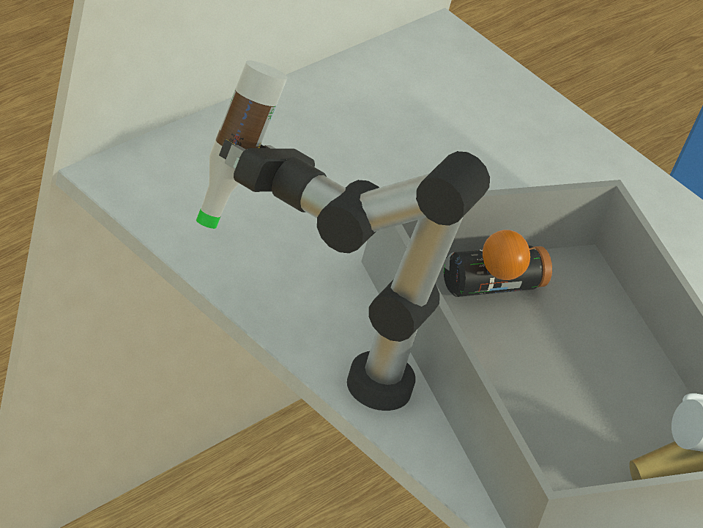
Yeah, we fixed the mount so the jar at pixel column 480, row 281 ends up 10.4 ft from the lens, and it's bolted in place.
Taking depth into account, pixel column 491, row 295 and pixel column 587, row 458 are 0.9 ft apart.
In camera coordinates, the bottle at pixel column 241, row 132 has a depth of 9.6 ft.
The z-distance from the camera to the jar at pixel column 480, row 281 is 10.4 ft.
